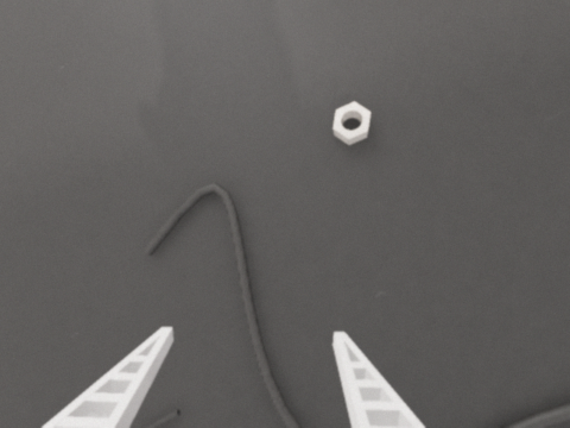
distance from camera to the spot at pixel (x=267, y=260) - 18.7 centimeters
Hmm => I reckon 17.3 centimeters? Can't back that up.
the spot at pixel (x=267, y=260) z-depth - 18.7 centimeters
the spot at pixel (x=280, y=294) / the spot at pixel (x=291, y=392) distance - 5.5 centimeters
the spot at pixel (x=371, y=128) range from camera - 18.4 centimeters
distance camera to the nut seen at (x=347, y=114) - 18.2 centimeters
